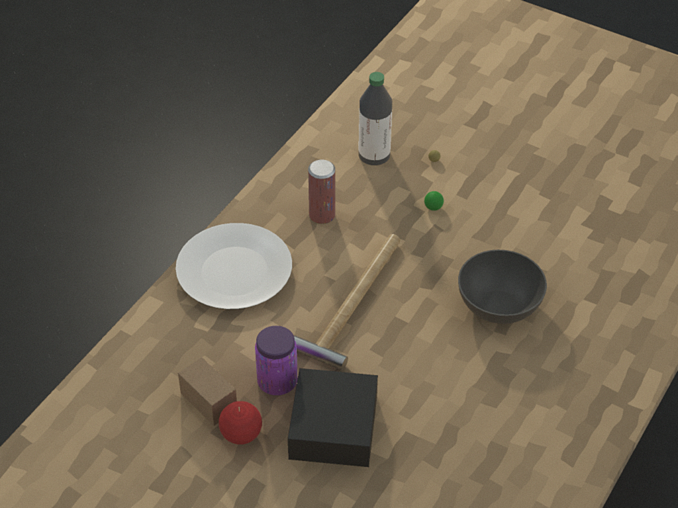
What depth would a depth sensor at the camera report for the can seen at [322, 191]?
about 2.59 m
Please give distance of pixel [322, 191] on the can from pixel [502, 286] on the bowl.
about 0.39 m
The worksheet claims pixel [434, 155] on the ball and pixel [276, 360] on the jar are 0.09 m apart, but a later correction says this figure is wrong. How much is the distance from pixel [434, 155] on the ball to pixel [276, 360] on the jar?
about 0.68 m
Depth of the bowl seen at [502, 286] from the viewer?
about 2.54 m
